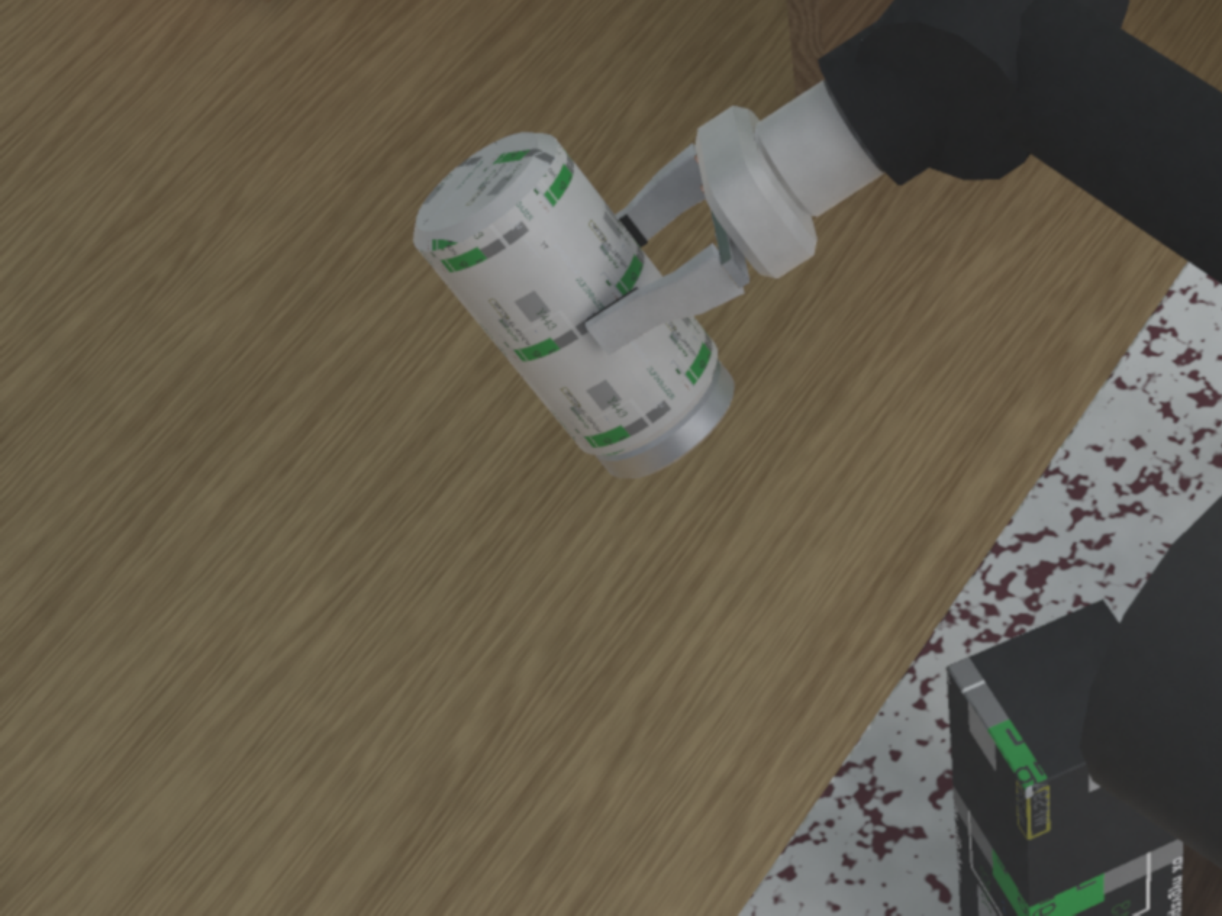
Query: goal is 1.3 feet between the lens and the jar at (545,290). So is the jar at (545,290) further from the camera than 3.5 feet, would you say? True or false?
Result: True.
